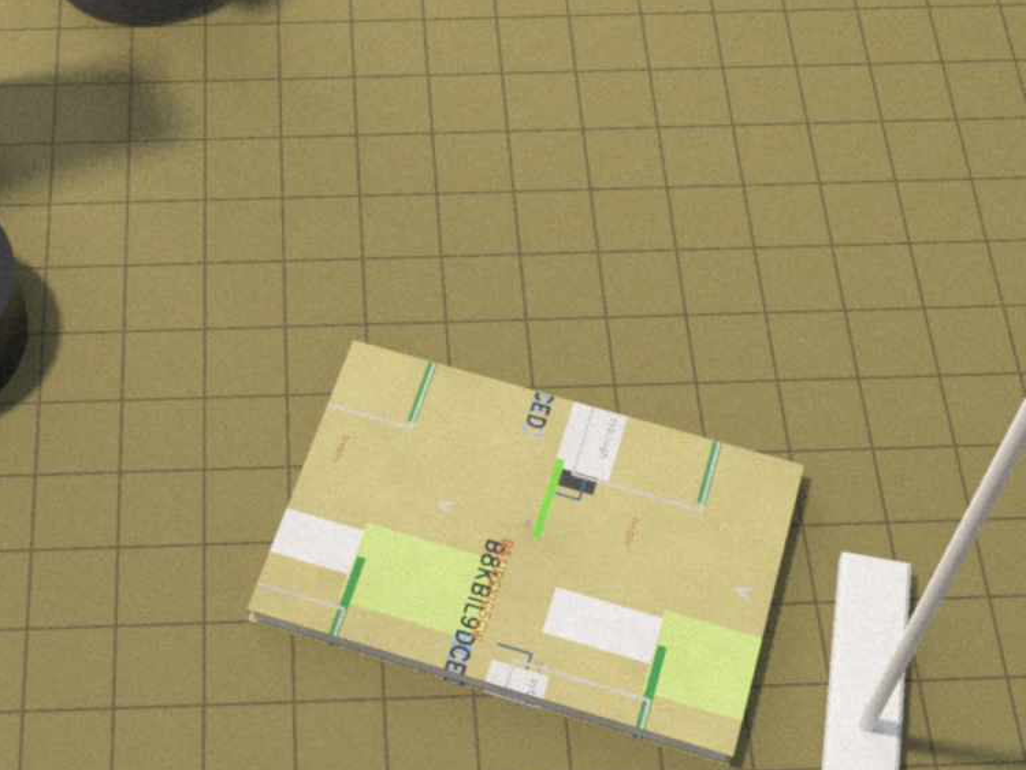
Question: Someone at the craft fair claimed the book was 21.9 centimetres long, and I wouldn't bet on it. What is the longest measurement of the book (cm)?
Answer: Roughly 21.3 centimetres

